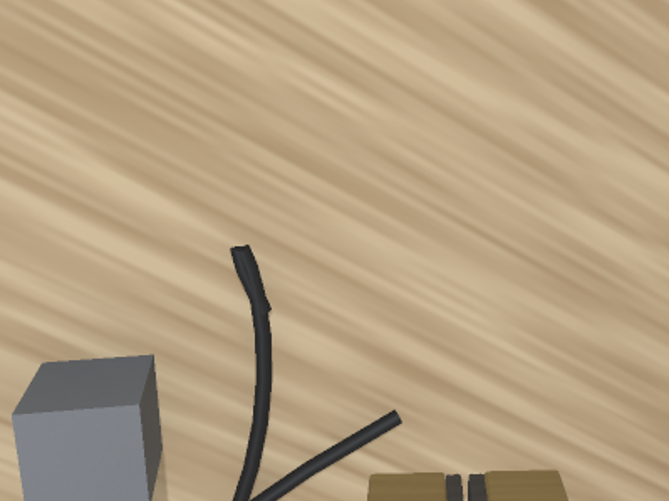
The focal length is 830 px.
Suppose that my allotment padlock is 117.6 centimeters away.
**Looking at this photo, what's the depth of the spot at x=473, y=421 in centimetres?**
approx. 22.1 centimeters

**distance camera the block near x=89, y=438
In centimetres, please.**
approx. 18.4 centimeters

